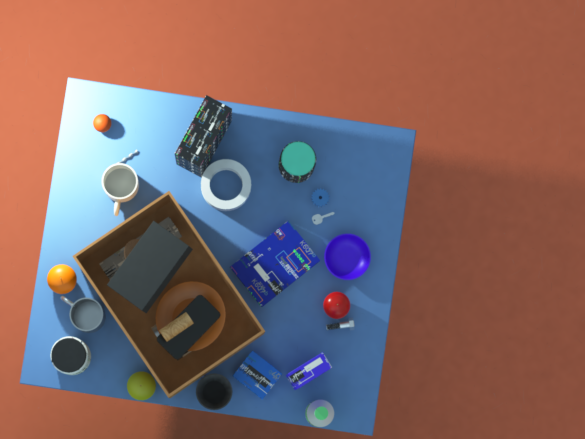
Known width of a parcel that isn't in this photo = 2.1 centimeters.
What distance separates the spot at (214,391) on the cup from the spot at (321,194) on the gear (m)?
0.52 m
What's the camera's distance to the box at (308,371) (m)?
4.78 m
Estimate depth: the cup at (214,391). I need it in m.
4.96 m
